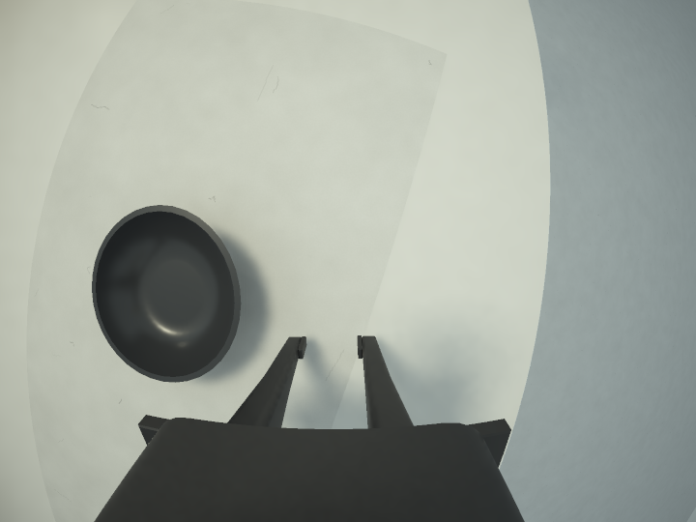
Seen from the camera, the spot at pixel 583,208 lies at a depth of 0.848 m.
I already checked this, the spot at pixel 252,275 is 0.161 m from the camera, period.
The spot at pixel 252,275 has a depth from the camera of 0.161 m.
